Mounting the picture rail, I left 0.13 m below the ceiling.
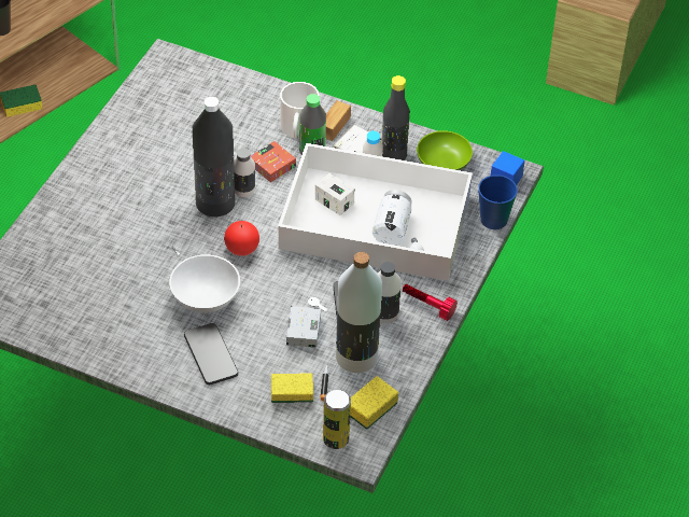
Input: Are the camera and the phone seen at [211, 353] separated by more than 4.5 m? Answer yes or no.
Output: no
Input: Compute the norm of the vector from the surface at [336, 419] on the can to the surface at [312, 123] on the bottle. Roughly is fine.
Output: approx. 0.8 m
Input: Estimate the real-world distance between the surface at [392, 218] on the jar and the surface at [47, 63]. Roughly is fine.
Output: approx. 1.7 m
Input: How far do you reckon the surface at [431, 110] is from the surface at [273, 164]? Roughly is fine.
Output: approx. 1.2 m
